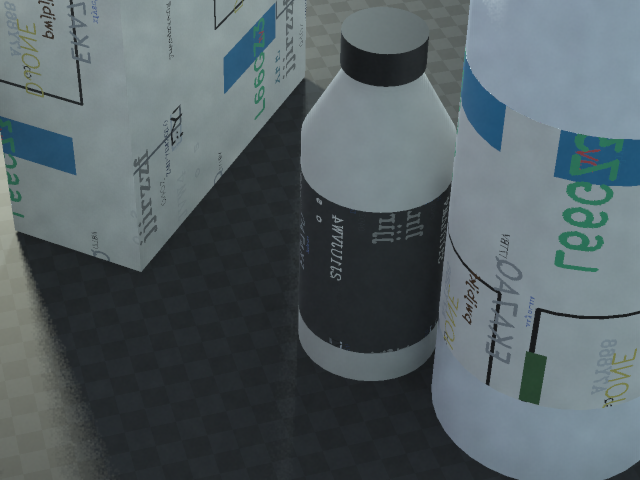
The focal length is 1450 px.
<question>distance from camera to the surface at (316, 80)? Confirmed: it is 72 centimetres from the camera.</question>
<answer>72 centimetres</answer>
